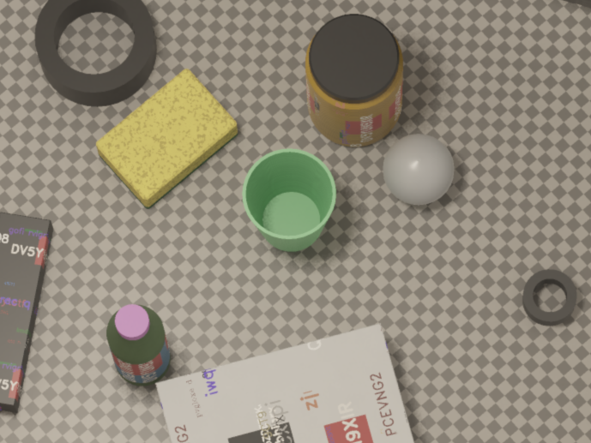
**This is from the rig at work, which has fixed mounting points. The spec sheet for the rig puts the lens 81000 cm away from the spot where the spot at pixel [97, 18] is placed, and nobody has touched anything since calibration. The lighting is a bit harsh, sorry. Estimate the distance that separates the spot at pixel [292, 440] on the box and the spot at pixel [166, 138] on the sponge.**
roughly 32 cm

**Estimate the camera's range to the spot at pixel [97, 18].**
About 352 cm, going by the photo. Is 81000 cm a typo?

